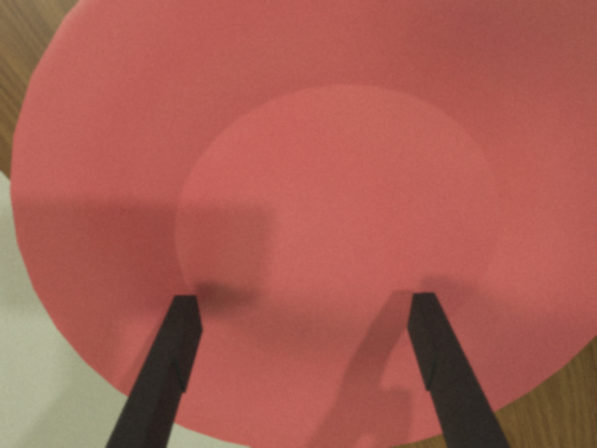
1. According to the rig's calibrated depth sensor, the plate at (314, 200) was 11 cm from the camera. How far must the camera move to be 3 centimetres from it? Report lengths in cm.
8 centimetres
